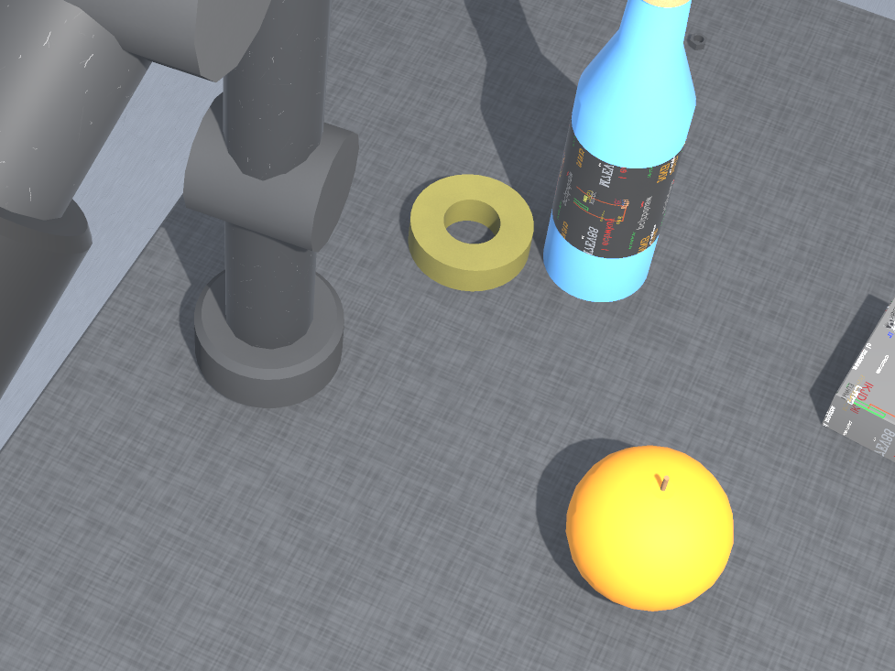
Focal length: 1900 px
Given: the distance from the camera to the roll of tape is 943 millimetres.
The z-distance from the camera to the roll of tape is 943 millimetres.
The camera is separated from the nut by 1058 millimetres.
